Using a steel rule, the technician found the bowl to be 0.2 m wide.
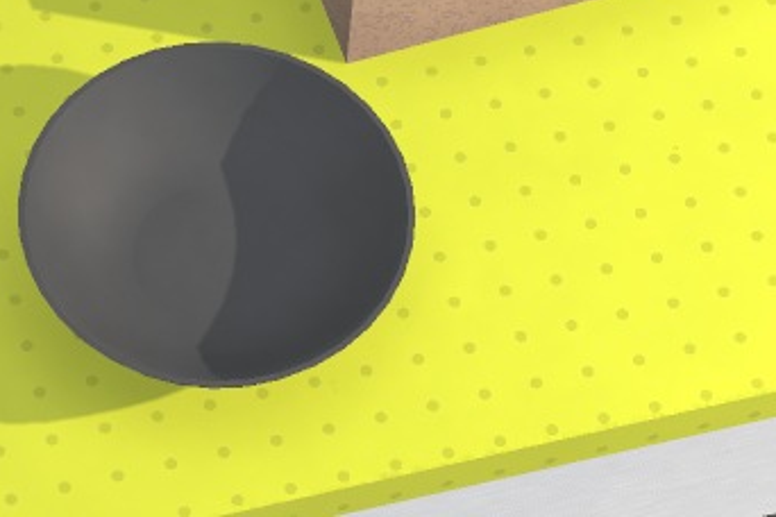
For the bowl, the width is 0.2 m.
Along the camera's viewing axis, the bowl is 2.17 m out.
